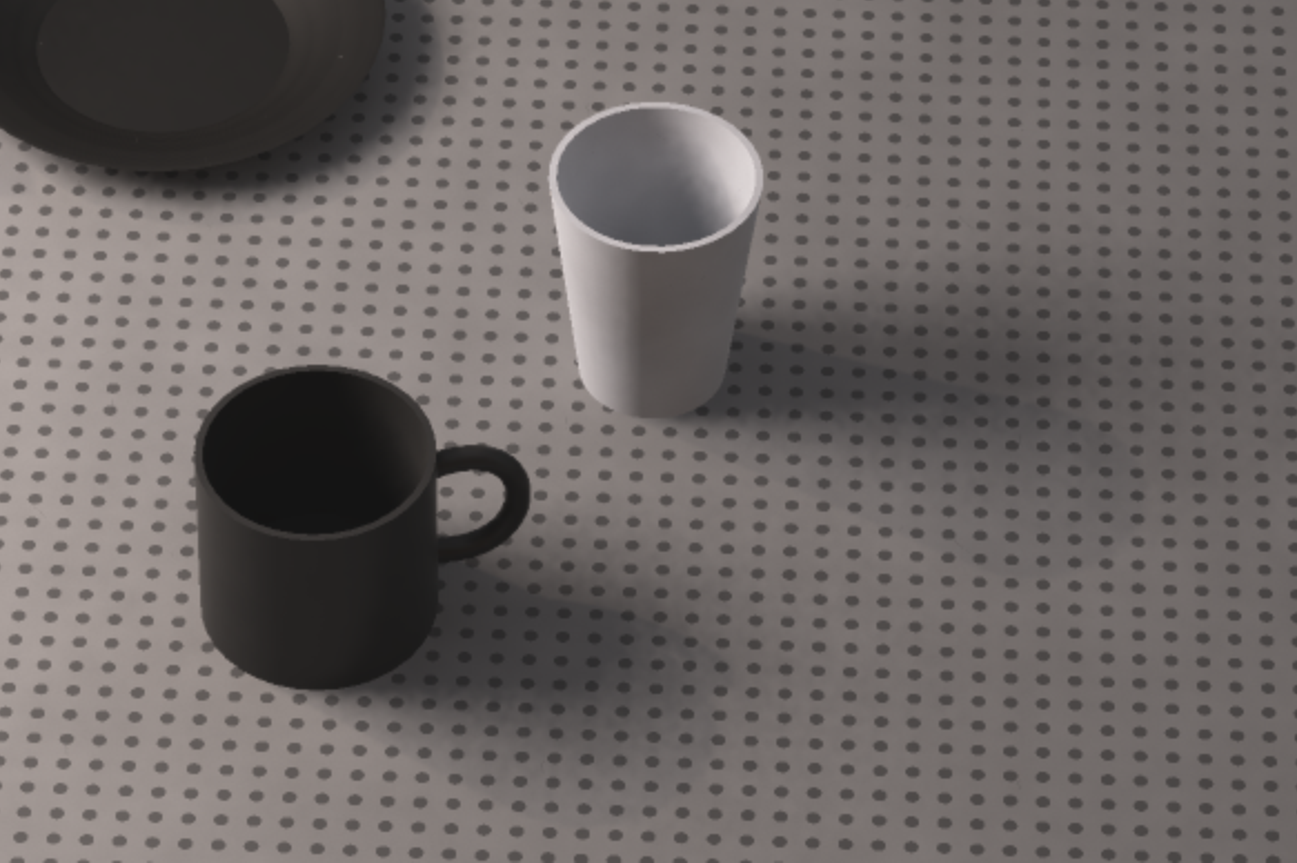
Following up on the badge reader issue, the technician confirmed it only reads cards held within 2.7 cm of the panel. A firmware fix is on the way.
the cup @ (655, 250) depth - 274 cm.
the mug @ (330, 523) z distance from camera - 277 cm.
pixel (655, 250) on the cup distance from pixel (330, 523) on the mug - 17 cm.
